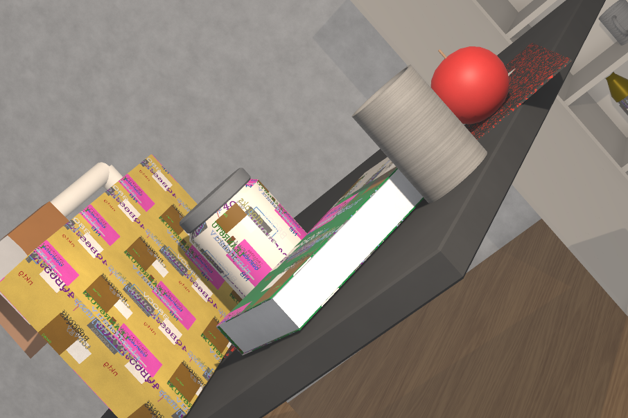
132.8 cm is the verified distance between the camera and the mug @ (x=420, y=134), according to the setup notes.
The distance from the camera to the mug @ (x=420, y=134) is 132.8 cm.
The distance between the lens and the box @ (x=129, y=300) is 144.4 cm.
